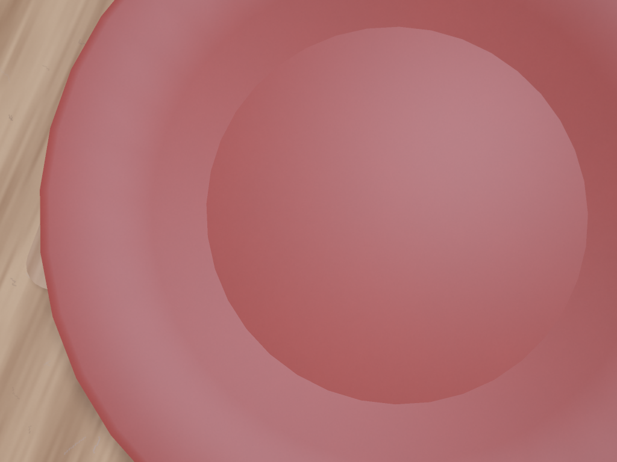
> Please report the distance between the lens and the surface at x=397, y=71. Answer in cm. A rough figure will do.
About 22 centimeters.
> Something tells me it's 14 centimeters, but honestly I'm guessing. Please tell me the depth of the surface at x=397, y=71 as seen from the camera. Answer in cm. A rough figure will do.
About 22 centimeters.
